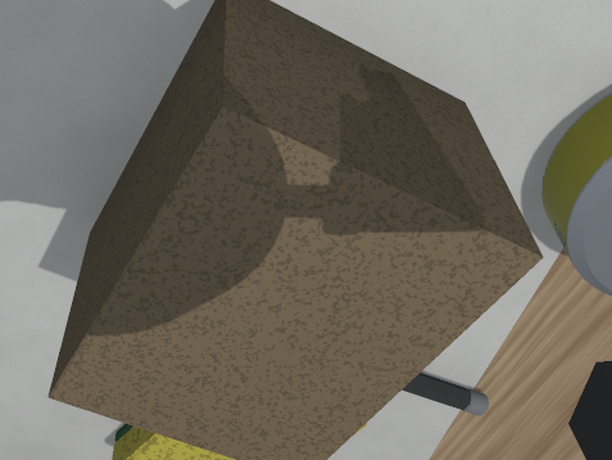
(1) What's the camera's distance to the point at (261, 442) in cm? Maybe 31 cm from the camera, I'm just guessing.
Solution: Estimated at 24.5 cm.
